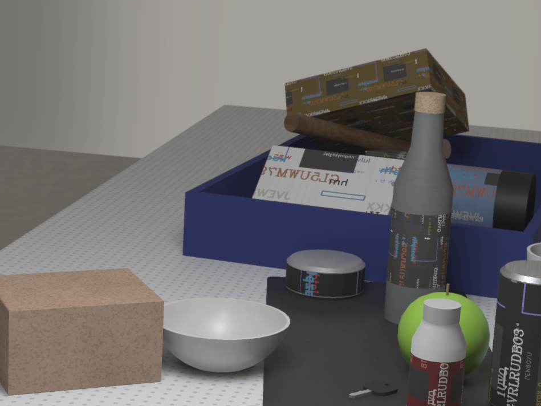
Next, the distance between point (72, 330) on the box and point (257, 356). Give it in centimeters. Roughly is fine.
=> 17 cm
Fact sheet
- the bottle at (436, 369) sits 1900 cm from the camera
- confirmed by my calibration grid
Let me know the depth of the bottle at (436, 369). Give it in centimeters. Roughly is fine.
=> About 111 cm, going by the photo. Is 1900 cm a typo?
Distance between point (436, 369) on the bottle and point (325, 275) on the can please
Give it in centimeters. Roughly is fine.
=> 37 cm
